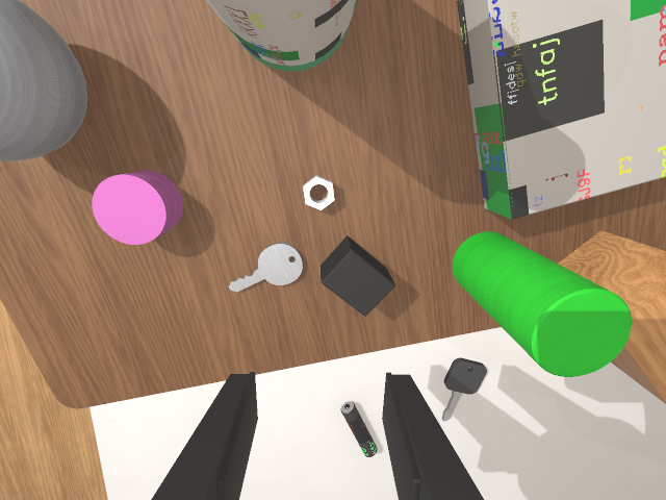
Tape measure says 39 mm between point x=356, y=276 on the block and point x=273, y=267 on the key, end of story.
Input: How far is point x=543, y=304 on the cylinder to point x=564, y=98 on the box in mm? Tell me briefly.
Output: Straight line: 71 mm.
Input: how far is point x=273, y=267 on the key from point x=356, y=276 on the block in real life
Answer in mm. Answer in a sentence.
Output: I'll go with the given 39 mm.
